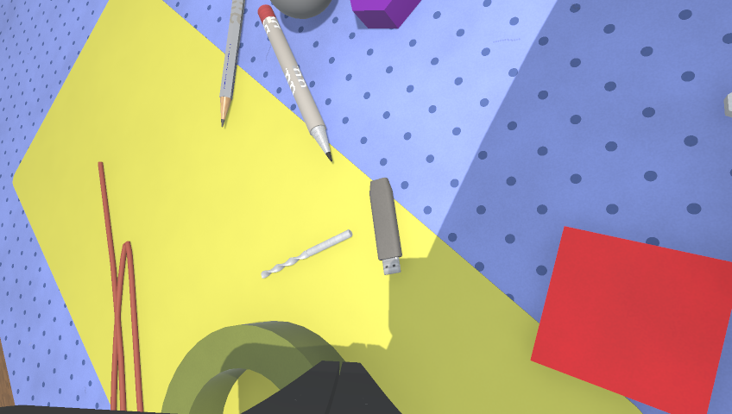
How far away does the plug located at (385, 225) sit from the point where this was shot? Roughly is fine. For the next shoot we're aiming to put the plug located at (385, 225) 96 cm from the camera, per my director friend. approximately 19 cm
